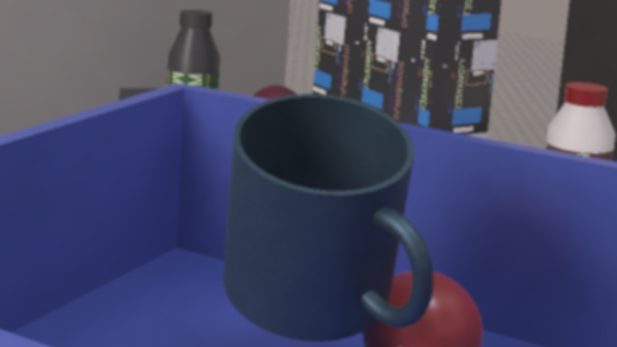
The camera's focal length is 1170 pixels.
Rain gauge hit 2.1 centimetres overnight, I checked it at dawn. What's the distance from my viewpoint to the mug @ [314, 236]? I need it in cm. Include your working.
Physical size ≈ 9.0 cm
Opposite edges: (228, 217), (404, 217)
Size in pixels = 404 - 228 = 176 px
Depth = focal length * physical size / size in pixels = 1170 * 9.0 / 176 = 59.8 cm
